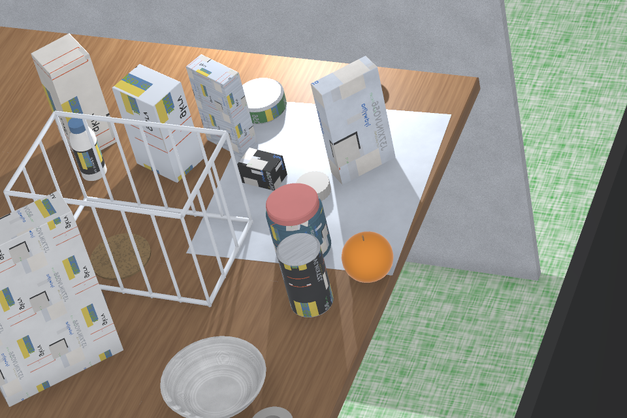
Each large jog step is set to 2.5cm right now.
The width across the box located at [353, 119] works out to 11cm.
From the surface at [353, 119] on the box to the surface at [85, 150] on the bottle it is 46cm.
